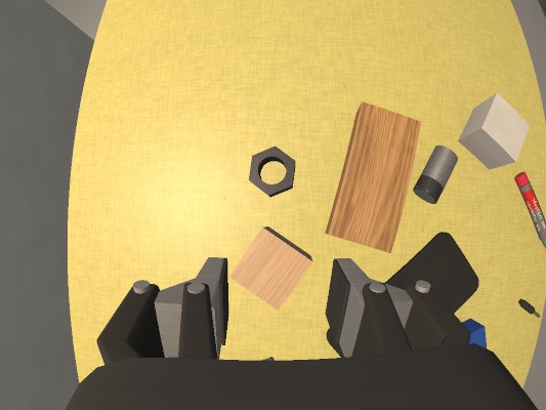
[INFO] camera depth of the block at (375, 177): 245 millimetres
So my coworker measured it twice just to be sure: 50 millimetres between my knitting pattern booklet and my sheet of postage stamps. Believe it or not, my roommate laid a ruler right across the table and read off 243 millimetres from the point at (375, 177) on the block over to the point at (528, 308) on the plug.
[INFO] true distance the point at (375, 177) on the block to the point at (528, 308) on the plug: 243 millimetres
